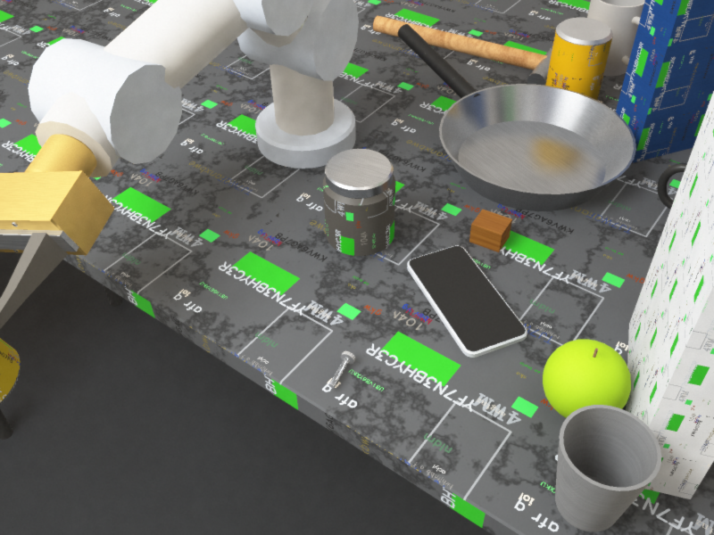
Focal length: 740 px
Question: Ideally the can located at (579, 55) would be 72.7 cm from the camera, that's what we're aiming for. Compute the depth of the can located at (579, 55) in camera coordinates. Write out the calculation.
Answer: Real size ≈ 7.2 cm
Opposite edges: (552, 49), (606, 62)
Size in the image = √((606 - 552)² + (62 - 49)²) = 56 px
Distance = focal length · real size / size in the image = 740 · 7.2 / 56 = 95.1 cm
